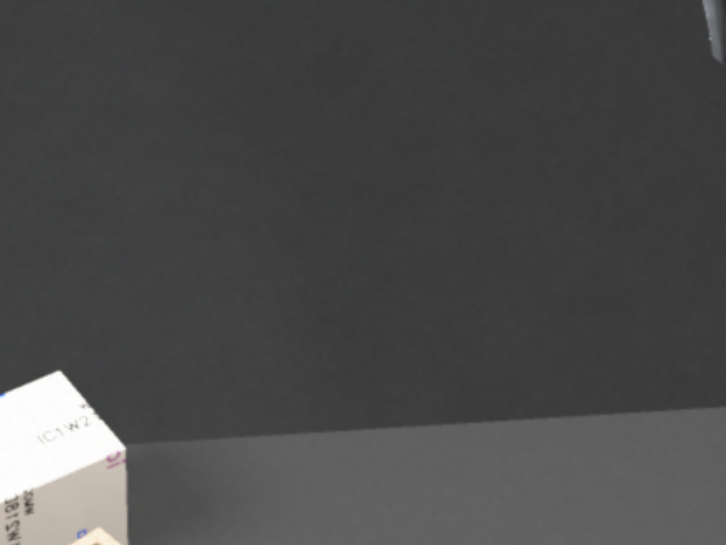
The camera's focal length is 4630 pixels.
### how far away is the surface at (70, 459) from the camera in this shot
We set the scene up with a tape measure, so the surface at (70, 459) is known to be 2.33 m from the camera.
2.33 m

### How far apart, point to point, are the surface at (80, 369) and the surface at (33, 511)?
1.21 m

